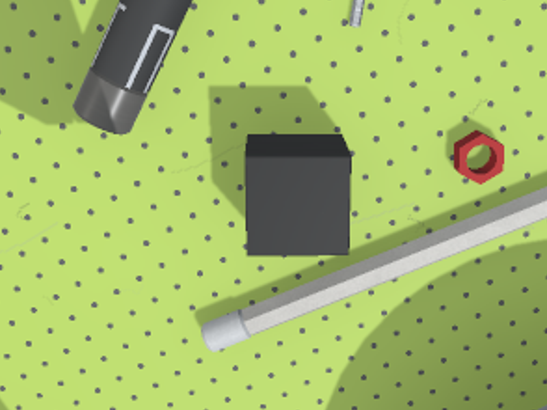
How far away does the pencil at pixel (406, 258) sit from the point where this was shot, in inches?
roughly 8.7in

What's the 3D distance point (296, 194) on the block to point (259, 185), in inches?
roughly 0.4in

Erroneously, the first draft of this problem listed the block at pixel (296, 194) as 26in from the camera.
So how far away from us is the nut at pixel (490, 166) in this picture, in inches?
roughly 8.6in

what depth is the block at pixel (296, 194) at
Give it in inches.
roughly 7.7in

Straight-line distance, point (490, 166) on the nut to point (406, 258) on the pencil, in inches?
roughly 1.4in

